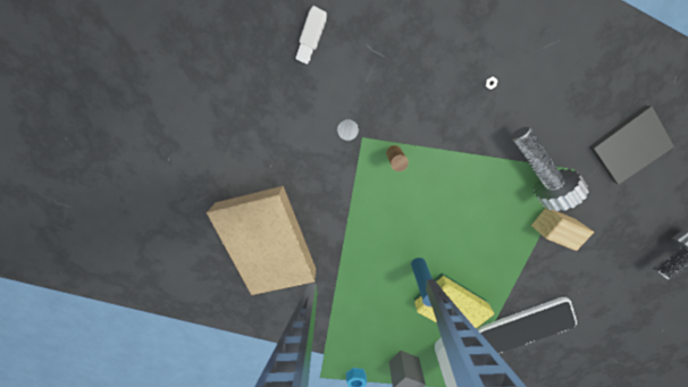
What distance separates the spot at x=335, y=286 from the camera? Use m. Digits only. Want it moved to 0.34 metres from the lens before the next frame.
0.42

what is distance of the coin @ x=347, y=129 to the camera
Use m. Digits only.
0.317

